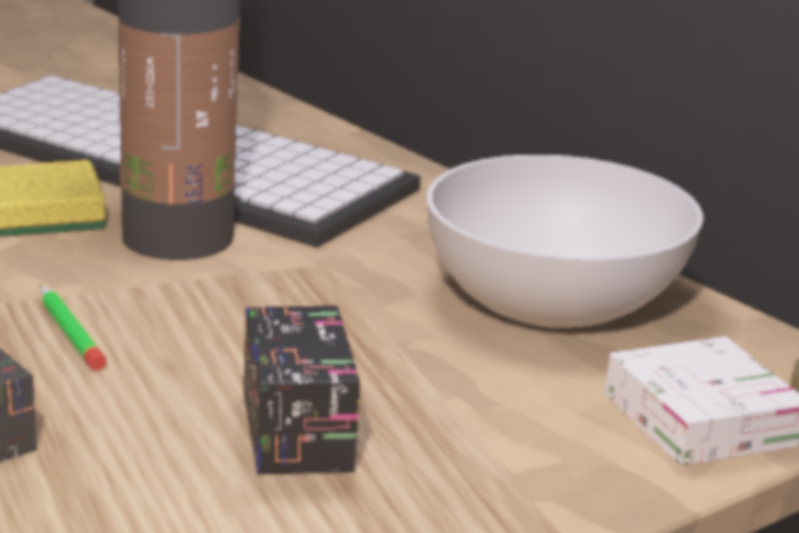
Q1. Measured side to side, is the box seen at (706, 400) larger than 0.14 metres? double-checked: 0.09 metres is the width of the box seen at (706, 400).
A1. No.

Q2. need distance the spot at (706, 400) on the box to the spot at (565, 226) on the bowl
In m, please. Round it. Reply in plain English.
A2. I get 0.25 metres.

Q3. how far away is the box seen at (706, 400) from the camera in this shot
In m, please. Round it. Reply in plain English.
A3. Depth: 0.92 metres.

